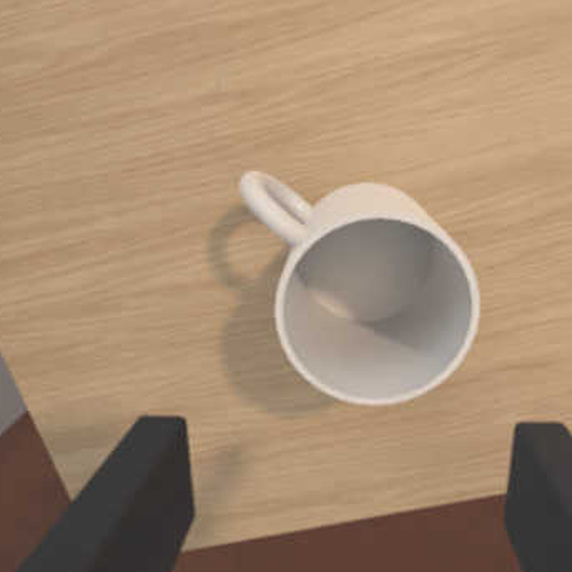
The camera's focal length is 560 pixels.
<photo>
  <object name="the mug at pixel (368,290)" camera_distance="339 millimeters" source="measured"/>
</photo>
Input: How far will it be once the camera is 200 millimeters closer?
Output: 139 millimeters.
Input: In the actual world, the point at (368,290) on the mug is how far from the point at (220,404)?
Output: 126 millimeters.
